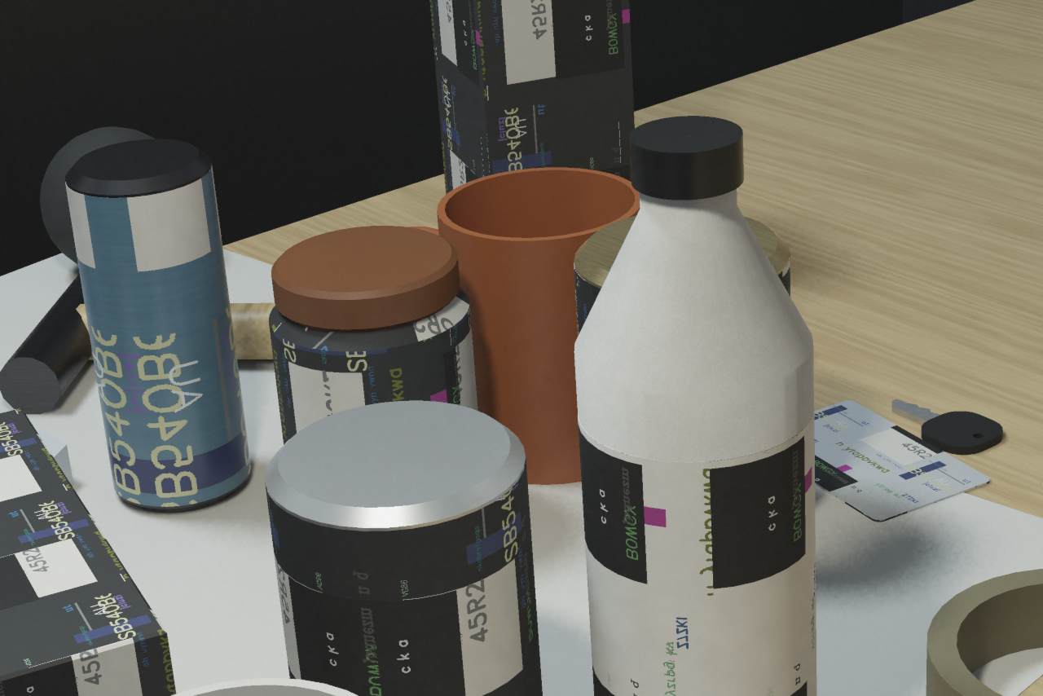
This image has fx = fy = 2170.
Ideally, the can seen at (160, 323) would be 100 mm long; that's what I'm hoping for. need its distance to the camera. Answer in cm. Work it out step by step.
Physical size ≈ 14.0 cm
Opposite edges: (133, 140), (190, 510)
Size in pixels = √((190 - 133)² + (510 - 140)²) = 374 px
Depth = focal length × physical size / size in pixels = 2170 × 14.0 / 374 = 81.2 cm
